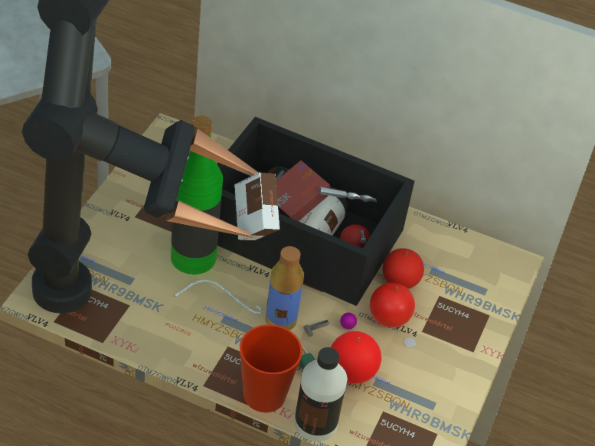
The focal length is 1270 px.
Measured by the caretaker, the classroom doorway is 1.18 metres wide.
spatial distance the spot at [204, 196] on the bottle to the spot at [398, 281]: 0.36 metres
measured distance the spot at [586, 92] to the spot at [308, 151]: 0.48 metres
